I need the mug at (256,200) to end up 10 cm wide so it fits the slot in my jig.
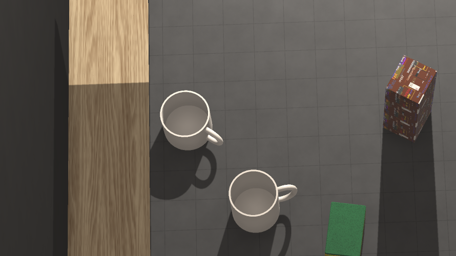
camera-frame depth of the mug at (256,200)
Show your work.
Physical span ≈ 10.5 cm
Edges: (232, 181), (278, 214)
Span in the image = sqrt((278 - 232)^2 + (214 - 181)^2) = 57 px
Focal length ≈ 1770 px
Distance from the camera = focal length * physical span / span in the image = 1770 * 10.5 / 57 = 326.1 cm
